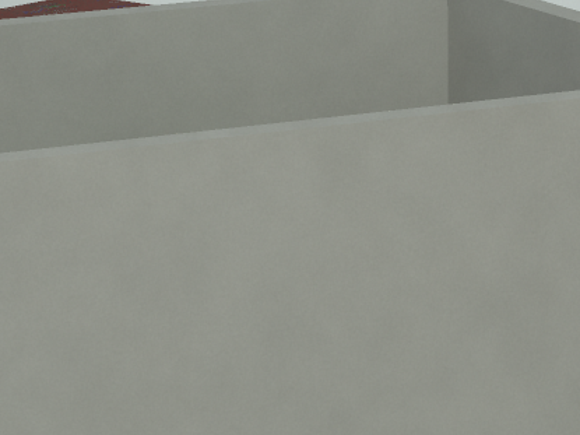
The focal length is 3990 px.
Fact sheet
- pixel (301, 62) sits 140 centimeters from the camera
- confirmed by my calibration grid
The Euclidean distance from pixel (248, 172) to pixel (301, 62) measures 24 centimeters.
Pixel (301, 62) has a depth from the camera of 140 centimeters.
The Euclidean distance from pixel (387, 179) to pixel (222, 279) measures 6 centimeters.
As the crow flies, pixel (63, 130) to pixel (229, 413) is 21 centimeters.
